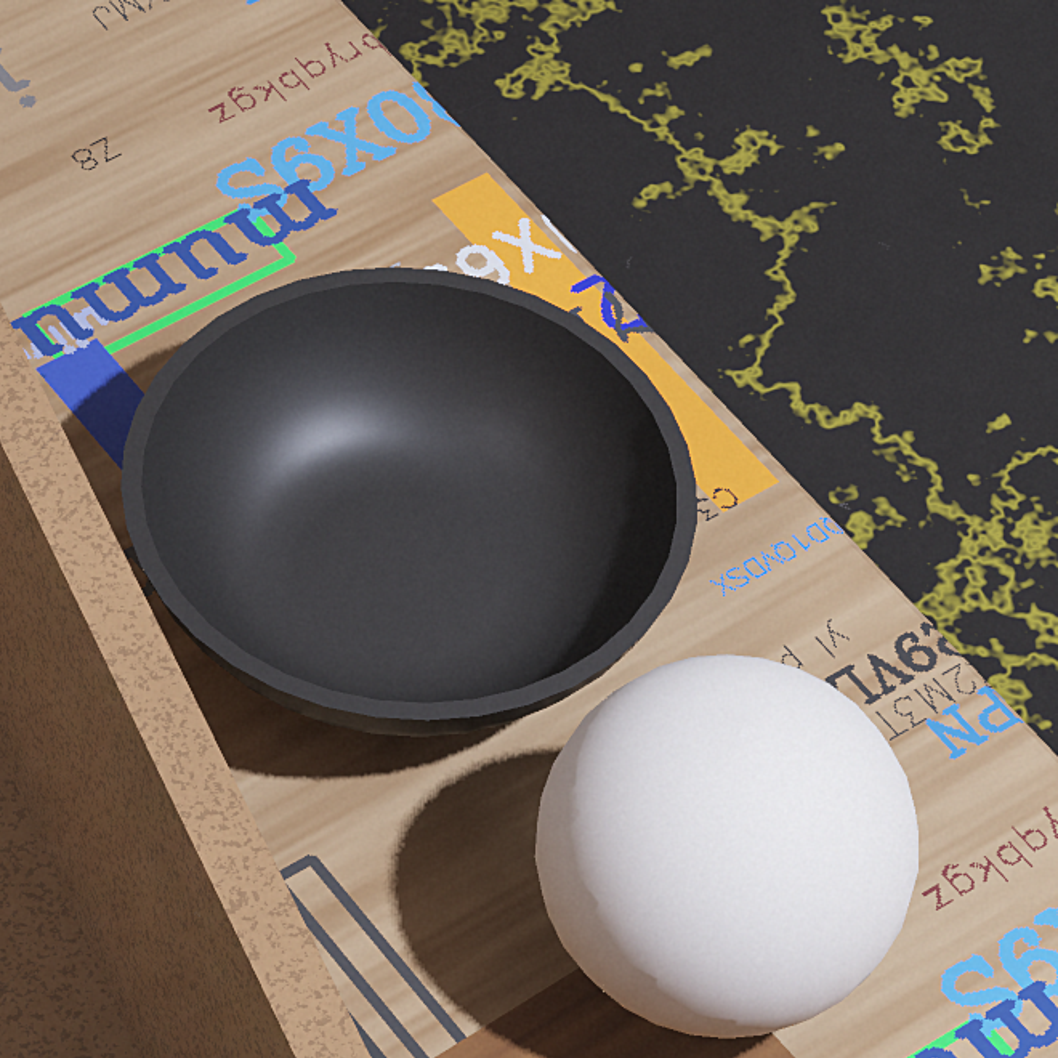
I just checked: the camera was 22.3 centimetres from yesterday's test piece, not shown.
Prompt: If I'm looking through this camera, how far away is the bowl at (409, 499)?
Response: 73.3 centimetres

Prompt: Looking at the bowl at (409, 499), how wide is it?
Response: 8.4 centimetres

